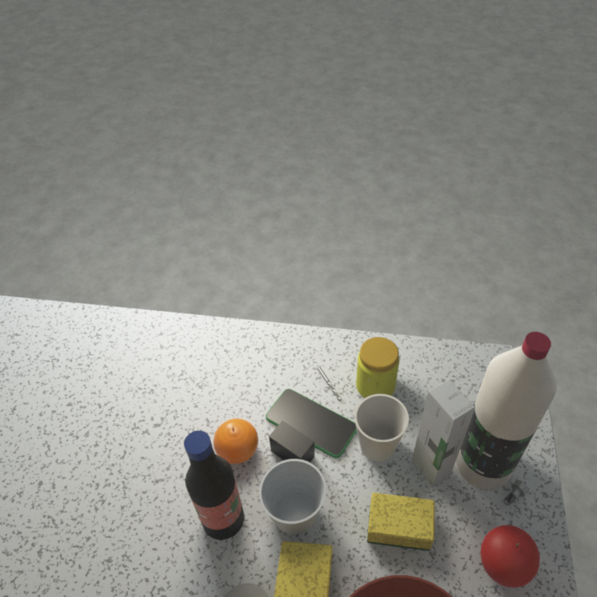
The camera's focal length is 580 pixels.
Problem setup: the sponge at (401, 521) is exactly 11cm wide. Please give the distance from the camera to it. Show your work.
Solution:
Physical size = 11.0 cm, as given
Edge pixels: (369, 517), (433, 525)
Apparent size = √((433 − 369)² + (525 − 517)²) = 64 px
Depth = focal length × physical size / apparent size = 580 × 11.0 / 64 = 99.7 cm
